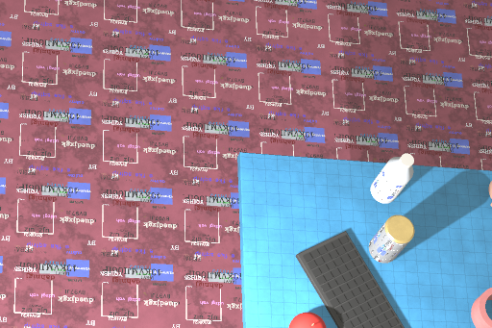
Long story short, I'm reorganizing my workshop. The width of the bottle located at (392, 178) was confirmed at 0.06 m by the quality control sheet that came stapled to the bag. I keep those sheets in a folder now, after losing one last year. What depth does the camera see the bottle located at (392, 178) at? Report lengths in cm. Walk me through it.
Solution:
Physical span = 6.0 cm (given)
Edge pixels: (382, 169), (404, 186)
Apparent span = √((404 − 382)² + (186 − 169)²) = 28 px
Focal length ≈ 1380 px
Distance from the camera = focal length × physical span / apparent span = 1380 × 6.0 / 28 = 295.7 cm
